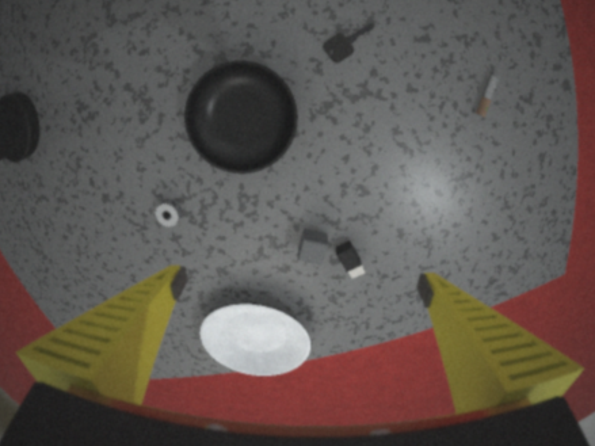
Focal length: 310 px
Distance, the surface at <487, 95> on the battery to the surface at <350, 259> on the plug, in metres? 0.224
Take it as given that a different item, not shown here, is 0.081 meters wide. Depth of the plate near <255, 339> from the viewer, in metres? 0.416
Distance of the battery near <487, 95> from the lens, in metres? 0.249
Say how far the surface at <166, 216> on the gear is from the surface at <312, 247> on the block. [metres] 0.164
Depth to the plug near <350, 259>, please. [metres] 0.331
